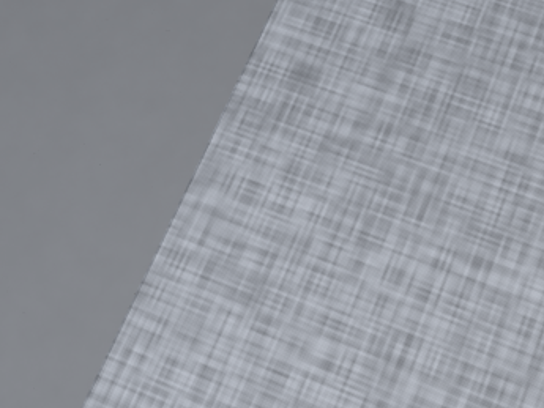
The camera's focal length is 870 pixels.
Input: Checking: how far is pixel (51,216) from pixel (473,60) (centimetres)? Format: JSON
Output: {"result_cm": 113}
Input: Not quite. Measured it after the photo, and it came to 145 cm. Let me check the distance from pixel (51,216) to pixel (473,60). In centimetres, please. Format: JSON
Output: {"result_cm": 145}
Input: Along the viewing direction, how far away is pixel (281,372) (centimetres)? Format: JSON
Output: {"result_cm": 52}
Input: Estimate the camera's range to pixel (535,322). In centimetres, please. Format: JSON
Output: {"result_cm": 51.5}
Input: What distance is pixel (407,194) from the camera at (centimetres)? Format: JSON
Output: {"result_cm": 55.1}
